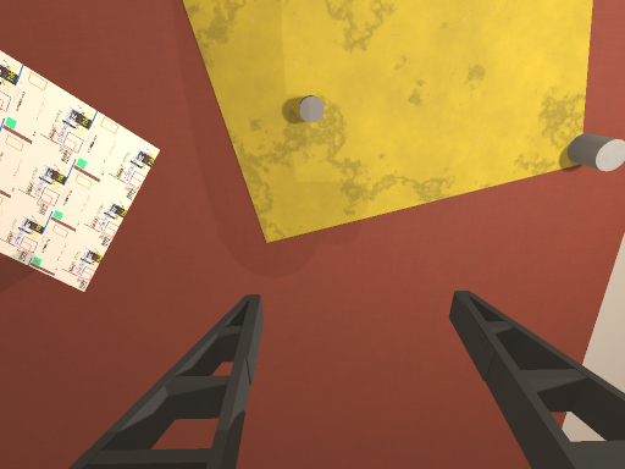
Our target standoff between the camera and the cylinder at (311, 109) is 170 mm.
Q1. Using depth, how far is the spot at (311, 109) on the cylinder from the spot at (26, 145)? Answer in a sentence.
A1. I get 292 mm.

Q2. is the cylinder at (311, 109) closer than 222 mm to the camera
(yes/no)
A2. No.

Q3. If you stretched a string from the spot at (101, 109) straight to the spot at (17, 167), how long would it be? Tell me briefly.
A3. About 115 mm.

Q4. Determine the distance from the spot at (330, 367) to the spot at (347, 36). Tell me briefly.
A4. Somewhere around 411 mm.

